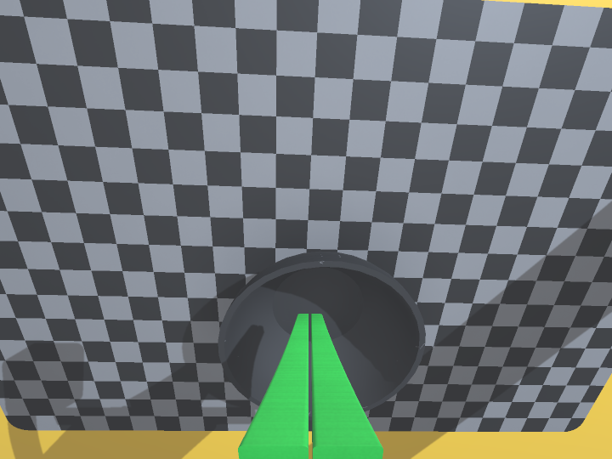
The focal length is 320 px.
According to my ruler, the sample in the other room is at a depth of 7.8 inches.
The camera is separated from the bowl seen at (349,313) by 7.5 inches.
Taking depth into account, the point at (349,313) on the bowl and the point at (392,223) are 2.4 inches apart.
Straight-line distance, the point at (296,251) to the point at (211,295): 2.3 inches.
